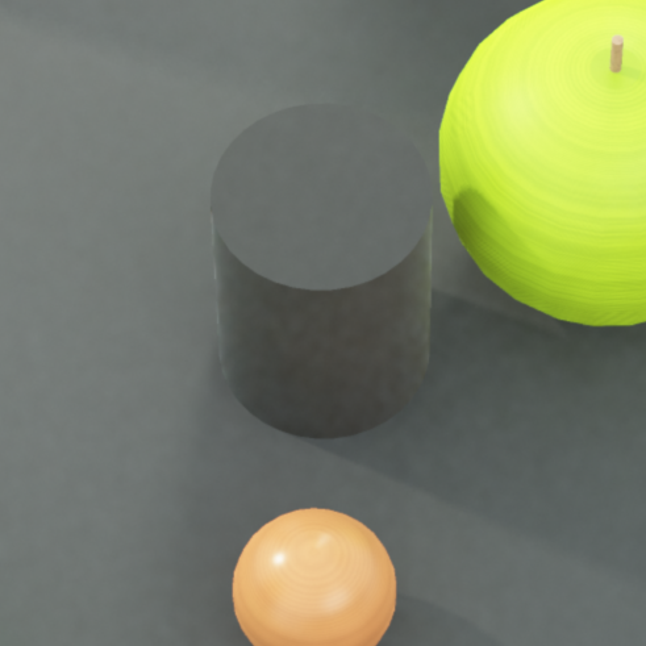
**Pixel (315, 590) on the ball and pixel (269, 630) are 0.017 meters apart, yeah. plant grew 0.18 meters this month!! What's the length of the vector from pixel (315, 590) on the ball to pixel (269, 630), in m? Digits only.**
0.017

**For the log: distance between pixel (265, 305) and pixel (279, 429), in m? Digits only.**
0.061

